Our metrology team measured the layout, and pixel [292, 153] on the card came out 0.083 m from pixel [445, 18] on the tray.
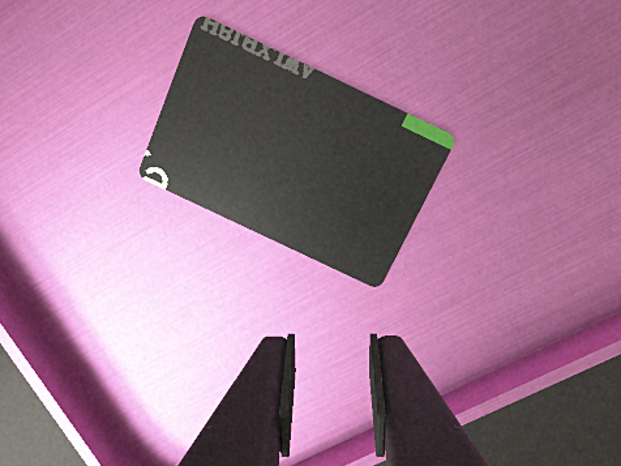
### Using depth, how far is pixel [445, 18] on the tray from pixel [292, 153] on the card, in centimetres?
8.3cm

